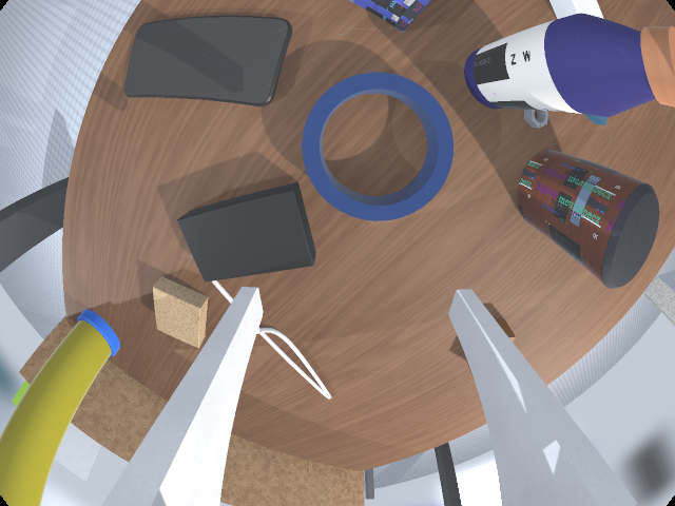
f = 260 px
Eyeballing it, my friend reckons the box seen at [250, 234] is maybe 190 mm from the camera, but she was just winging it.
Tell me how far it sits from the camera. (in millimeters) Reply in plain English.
The range from the camera to the box seen at [250, 234] is 180 mm.
